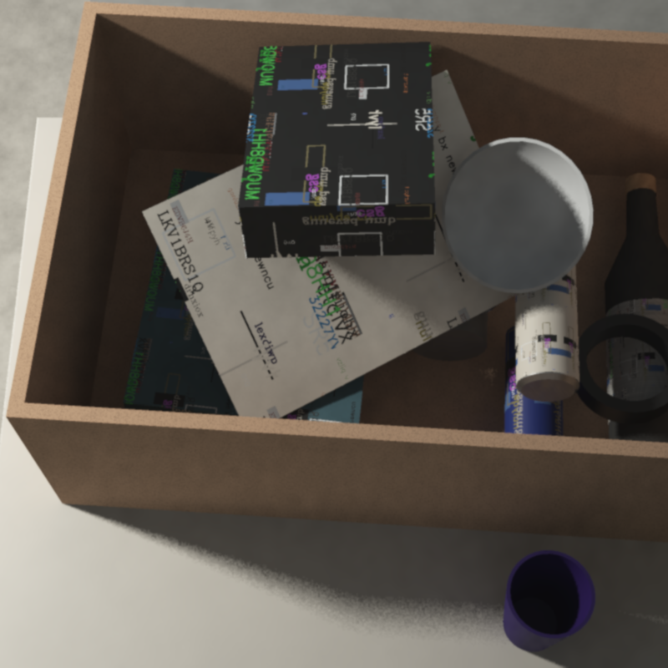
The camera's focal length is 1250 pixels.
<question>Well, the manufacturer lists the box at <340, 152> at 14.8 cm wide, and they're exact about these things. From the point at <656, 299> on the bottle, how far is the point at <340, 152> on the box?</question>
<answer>~33.1 cm</answer>
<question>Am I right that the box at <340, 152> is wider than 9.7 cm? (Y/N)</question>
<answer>Y</answer>
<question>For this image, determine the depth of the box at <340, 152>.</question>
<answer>~98.6 cm</answer>
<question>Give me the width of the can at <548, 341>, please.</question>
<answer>~4.9 cm</answer>
